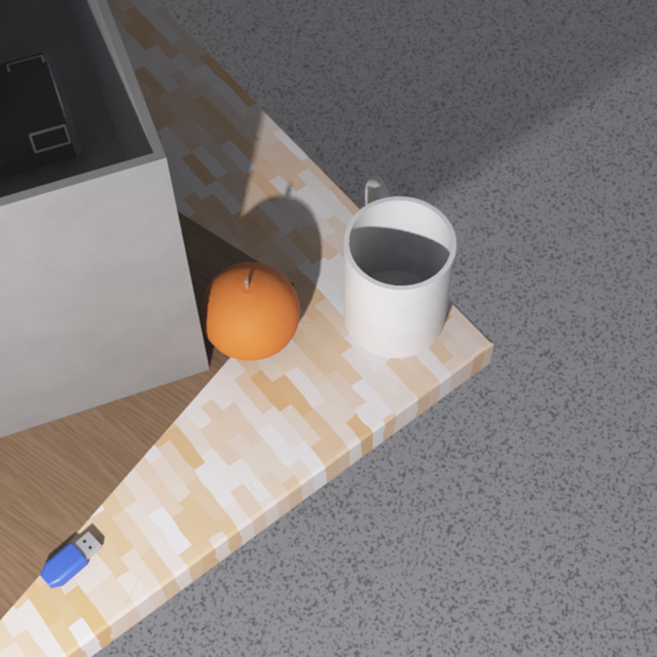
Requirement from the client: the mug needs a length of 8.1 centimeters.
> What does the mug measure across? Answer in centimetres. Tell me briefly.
Close to 6.5 cm.
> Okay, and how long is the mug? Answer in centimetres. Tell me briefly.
It comes to about 10.5 cm.
